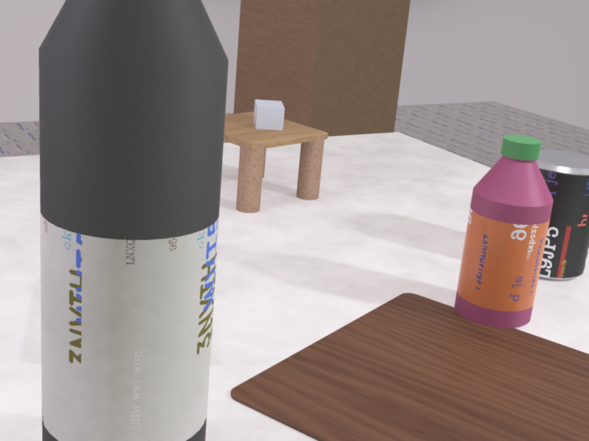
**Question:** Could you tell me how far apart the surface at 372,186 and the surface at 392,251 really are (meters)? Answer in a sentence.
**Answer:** The segment joining the surface at 372,186 and the surface at 392,251 has a length of 0.221 m.

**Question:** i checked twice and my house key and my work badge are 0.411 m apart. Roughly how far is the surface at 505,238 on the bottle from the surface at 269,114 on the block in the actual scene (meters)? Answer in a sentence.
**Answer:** The Euclidean distance from the surface at 505,238 on the bottle to the surface at 269,114 on the block measures 0.364 m.

